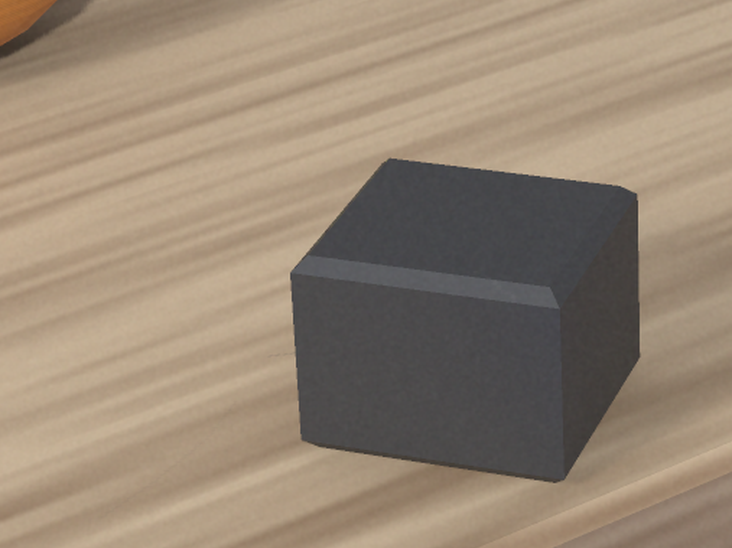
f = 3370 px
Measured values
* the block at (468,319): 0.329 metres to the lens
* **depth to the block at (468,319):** 0.329 metres
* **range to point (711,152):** 0.402 metres
